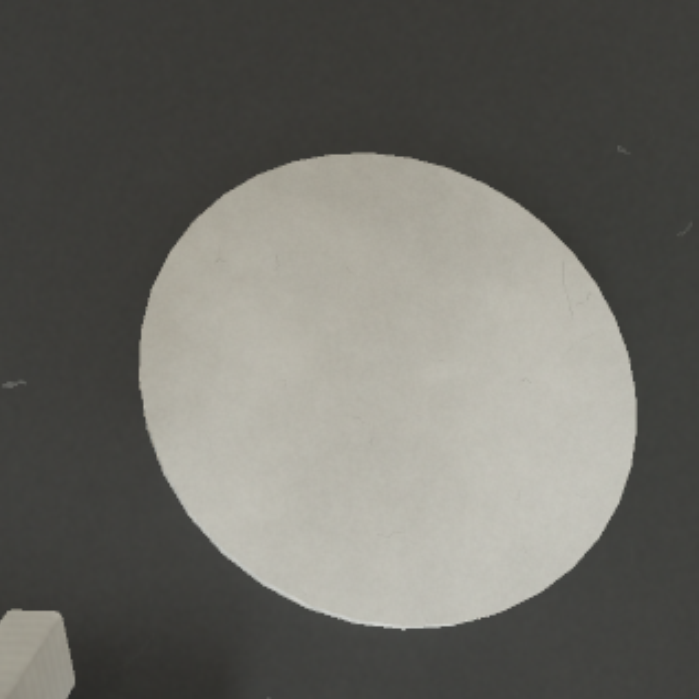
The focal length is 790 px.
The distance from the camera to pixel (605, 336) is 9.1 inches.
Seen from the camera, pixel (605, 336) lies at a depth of 9.1 inches.
